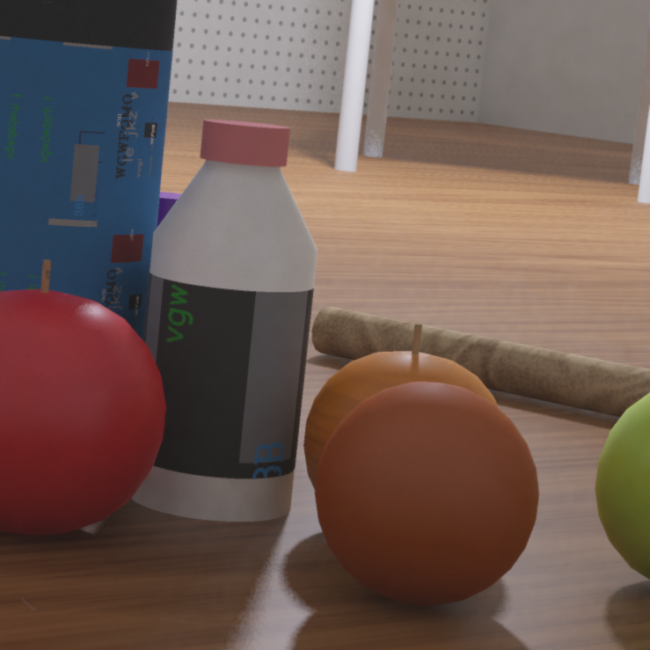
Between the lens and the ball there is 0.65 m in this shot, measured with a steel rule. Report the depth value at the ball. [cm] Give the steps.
Depth = 65.0 cm (from the question)
No estimate is needed, so the answer is 65.0 cm.
